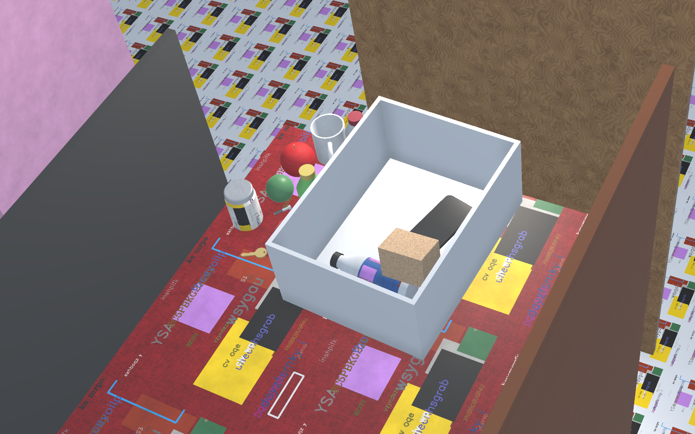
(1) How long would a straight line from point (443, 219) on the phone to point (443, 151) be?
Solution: Around 0.13m
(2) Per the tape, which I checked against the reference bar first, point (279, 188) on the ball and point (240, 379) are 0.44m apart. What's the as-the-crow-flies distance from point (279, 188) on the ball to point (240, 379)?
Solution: 0.44m
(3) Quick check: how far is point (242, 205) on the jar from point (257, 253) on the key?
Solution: Around 0.11m
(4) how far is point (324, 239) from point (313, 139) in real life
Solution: Around 0.25m
